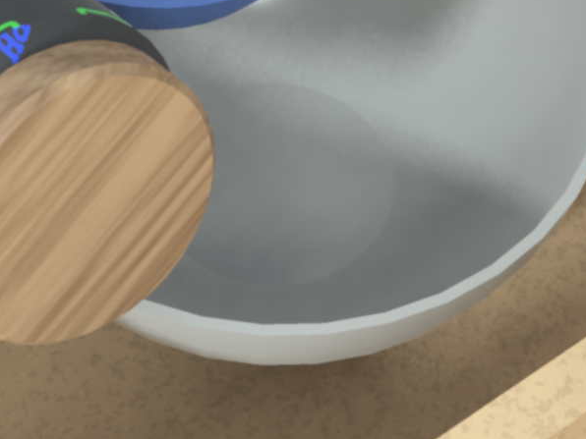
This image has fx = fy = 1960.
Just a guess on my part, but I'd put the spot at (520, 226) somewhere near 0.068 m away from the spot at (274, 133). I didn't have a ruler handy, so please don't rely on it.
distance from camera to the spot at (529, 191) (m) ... 0.536
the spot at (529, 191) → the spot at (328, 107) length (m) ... 0.077
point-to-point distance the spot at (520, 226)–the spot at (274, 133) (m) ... 0.089
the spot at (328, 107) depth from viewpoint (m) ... 0.584
